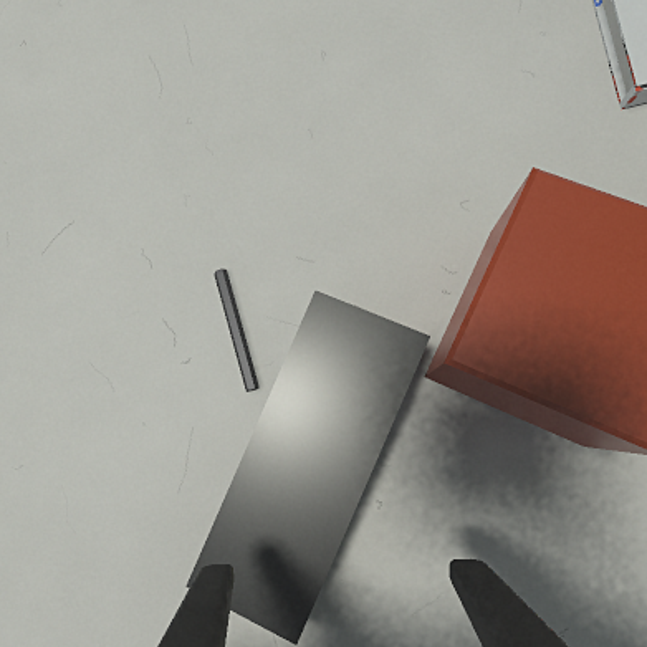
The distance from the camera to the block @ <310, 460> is 14.5 cm.
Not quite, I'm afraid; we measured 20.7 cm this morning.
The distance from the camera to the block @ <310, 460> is 20.7 cm.
